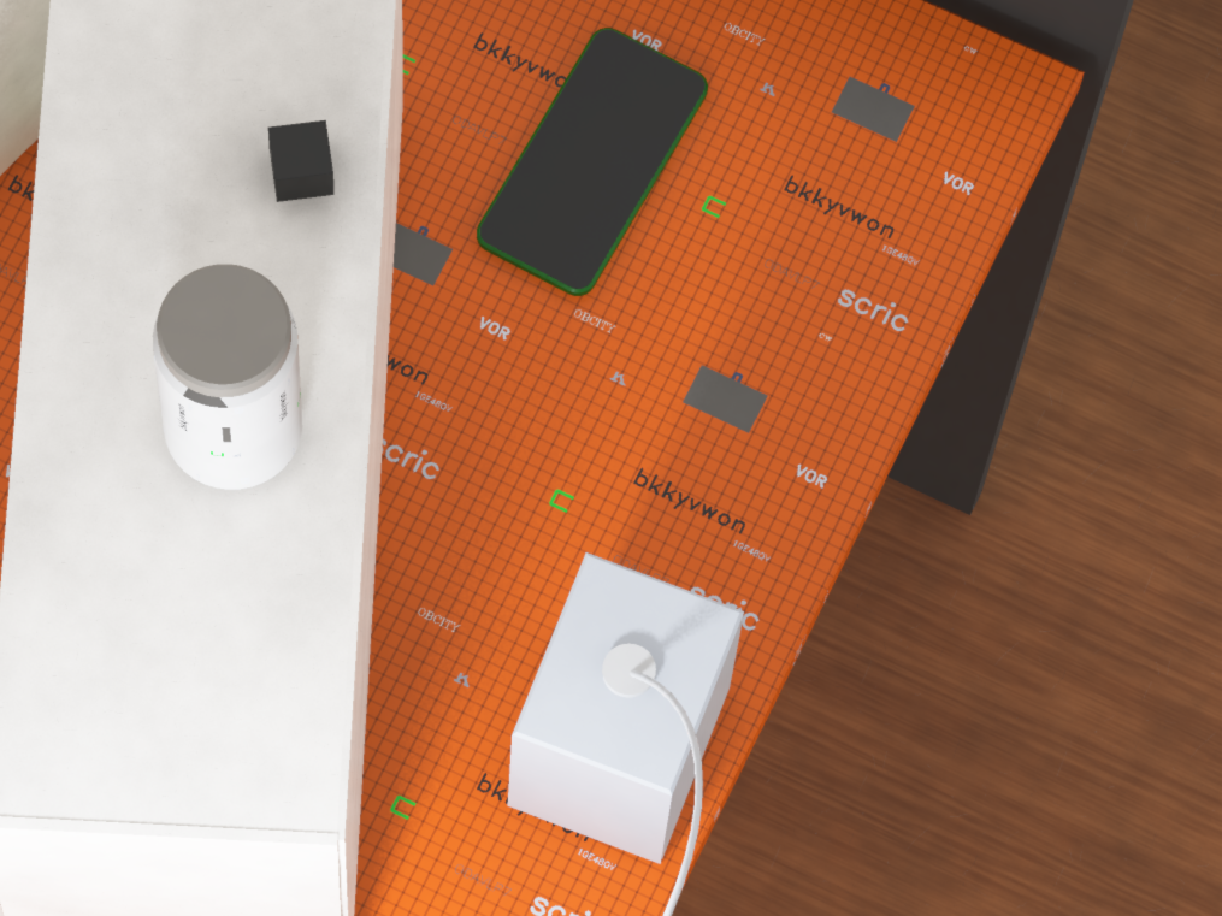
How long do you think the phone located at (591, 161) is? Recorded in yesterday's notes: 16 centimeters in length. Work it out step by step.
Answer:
True size ≈ 16.0 cm (from the question)
So the length is 16.0 cm.
